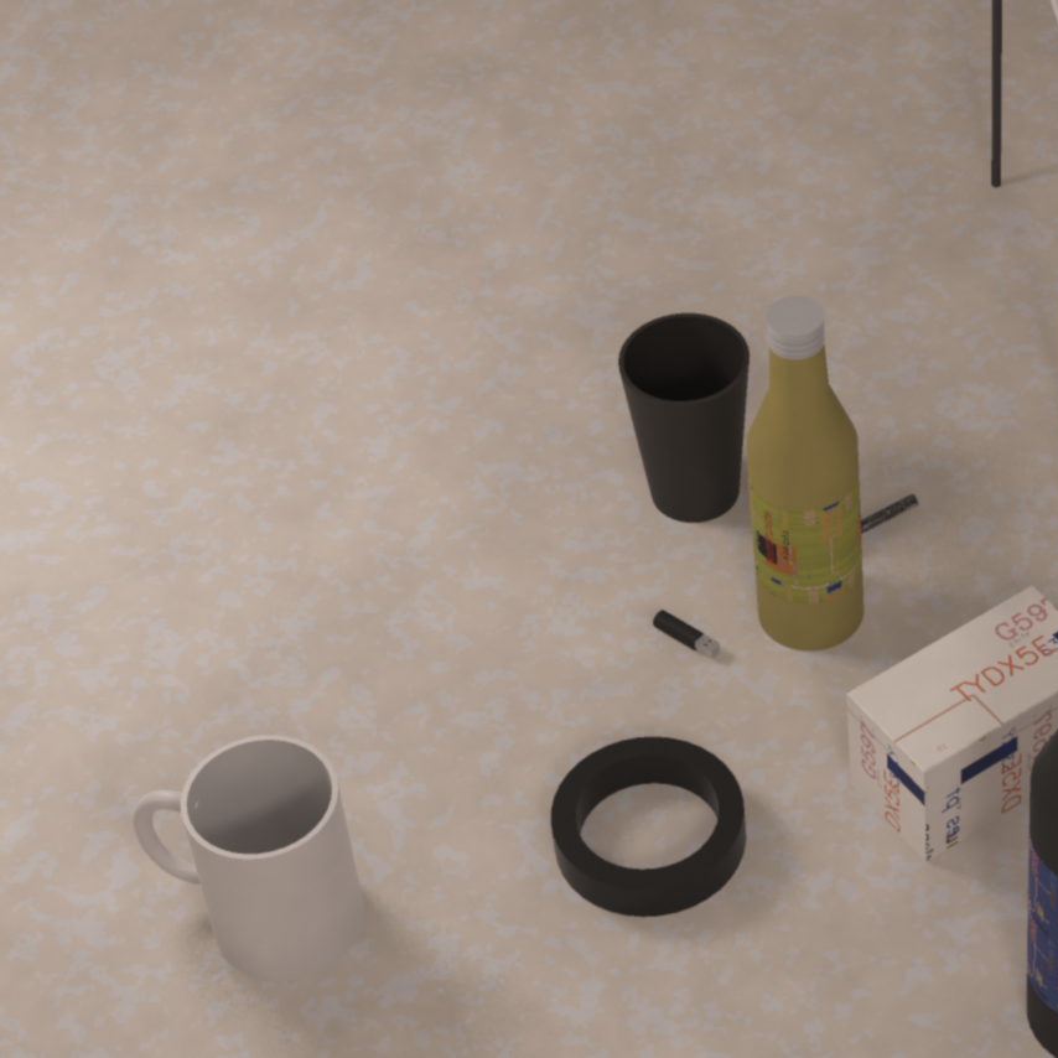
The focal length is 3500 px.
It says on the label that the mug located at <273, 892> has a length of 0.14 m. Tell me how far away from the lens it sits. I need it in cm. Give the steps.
Actual size = 14.0 cm (given)
Opposite edges: (205, 757), (335, 962)
Size in pixels = √((335 - 205)² + (962 - 757)²) = 243 px
Distance = focal length × actual size / size in pixels = 3500 × 14.0 / 243 = 201.6 cm
